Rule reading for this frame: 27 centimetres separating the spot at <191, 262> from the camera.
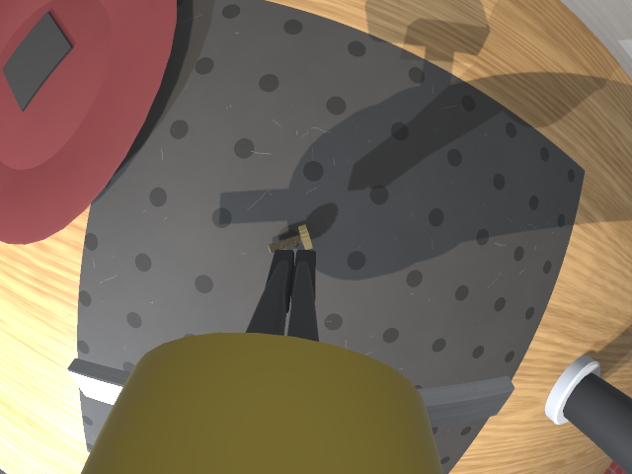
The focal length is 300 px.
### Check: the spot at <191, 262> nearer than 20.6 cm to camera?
no

